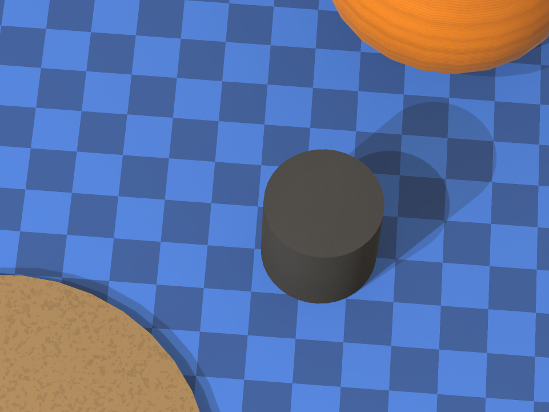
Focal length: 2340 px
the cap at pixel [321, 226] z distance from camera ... 531 mm
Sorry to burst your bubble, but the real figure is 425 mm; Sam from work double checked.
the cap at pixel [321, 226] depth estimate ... 425 mm
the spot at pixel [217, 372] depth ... 434 mm
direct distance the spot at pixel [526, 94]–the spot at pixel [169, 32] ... 72 mm
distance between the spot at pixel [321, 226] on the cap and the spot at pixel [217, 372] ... 35 mm
